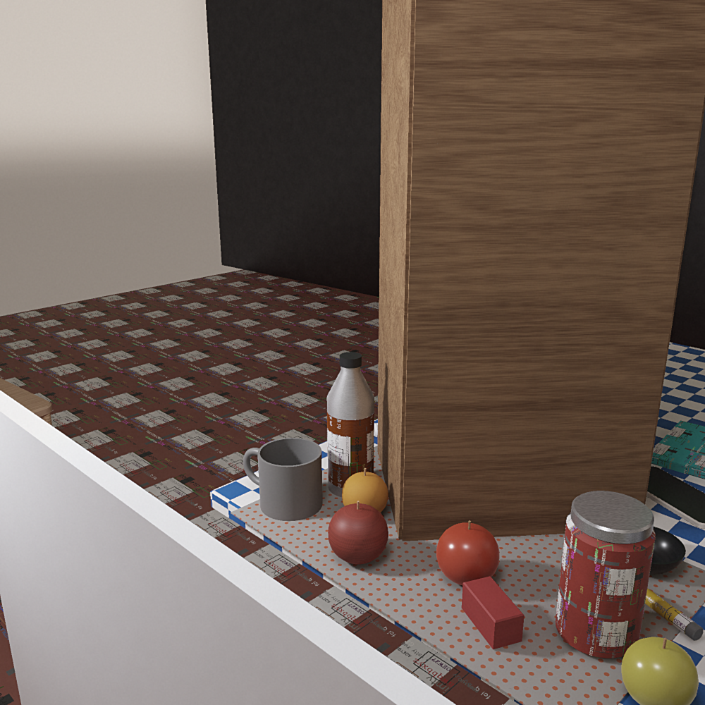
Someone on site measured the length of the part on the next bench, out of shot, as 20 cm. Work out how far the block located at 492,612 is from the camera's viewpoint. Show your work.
Actual size ~ 7.5 cm
Edges: (469, 581), (516, 642)
Size in the image = sqrt((516 - 469)**2 + (642 - 581)**2) = 77 px
Focal length ~ 720 px
Depth = focal length * actual size / size in the image = 720 * 7.5 / 77 = 70.1 cm
